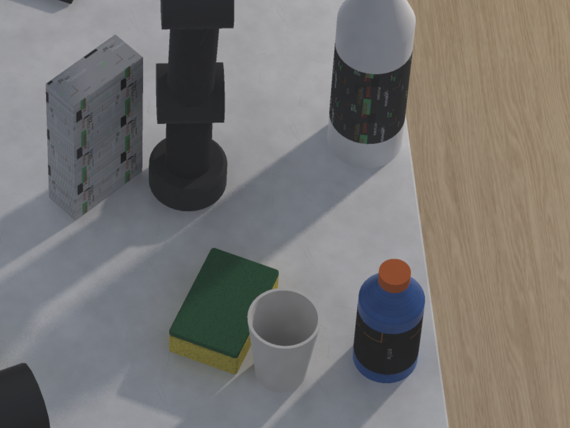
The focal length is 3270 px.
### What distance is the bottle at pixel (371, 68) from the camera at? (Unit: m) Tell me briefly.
Somewhere near 3.15m.

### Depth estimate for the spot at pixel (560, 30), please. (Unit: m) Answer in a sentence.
I'd estimate 4.57m.

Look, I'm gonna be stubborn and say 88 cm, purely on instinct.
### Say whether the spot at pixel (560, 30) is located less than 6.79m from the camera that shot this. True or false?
True

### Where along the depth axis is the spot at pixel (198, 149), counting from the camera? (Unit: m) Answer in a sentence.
I'd say 3.18m.

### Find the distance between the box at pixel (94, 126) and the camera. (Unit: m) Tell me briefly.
About 3.14m.

